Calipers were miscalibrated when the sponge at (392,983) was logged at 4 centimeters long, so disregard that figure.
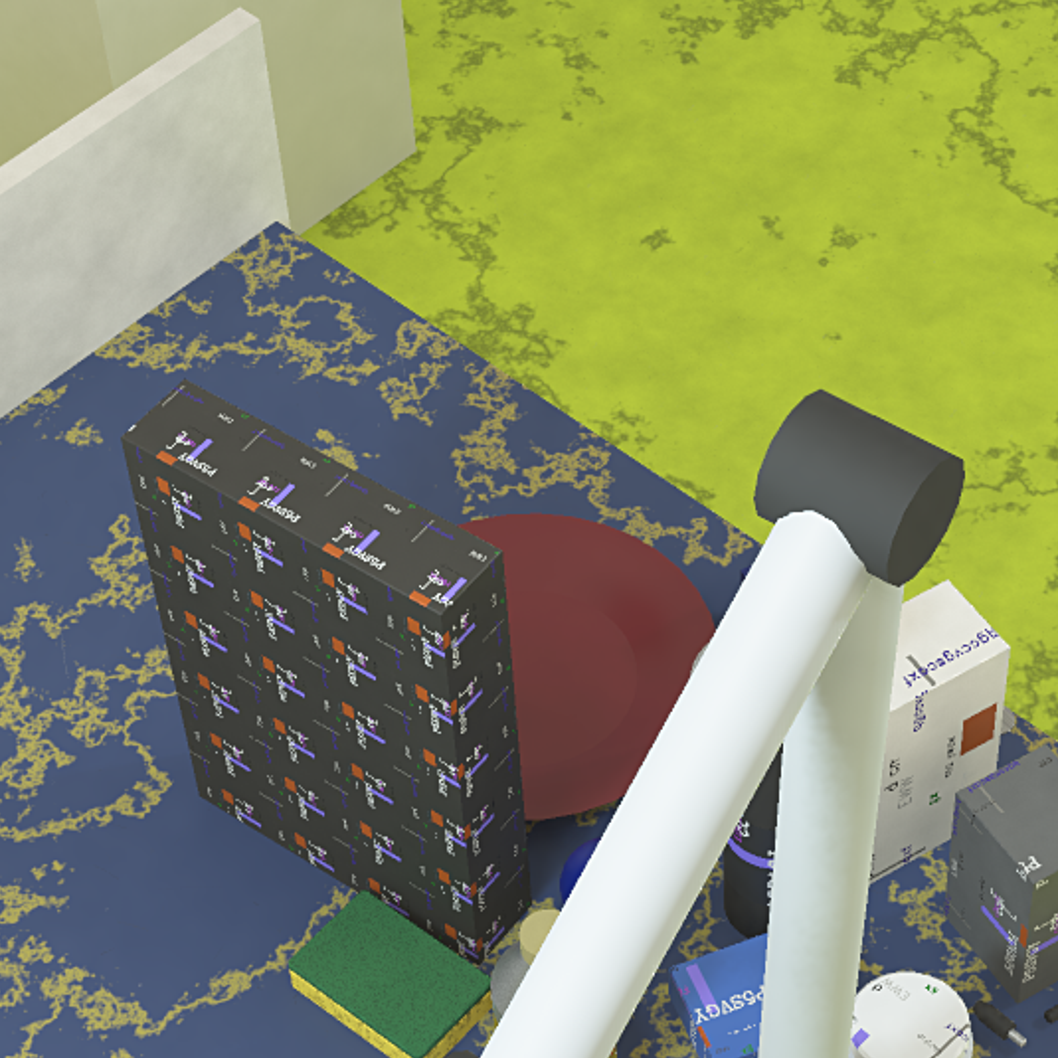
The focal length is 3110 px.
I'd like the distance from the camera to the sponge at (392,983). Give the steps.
Physical size ~ 10.6 cm
Edge pixels: (320, 930), (463, 1034)
Size in pixels = sqrt((463 - 320)**2 + (1034 - 930)**2) = 177 px
Distance = focal length * physical size / size in pixels = 3110 * 10.6 / 177 = 186.2 cm
